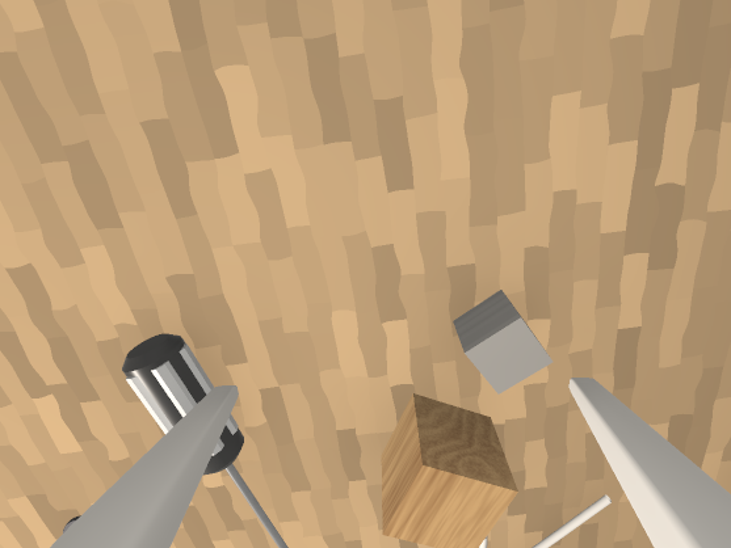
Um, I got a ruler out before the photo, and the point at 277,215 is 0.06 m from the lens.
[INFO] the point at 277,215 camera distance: 0.06 m
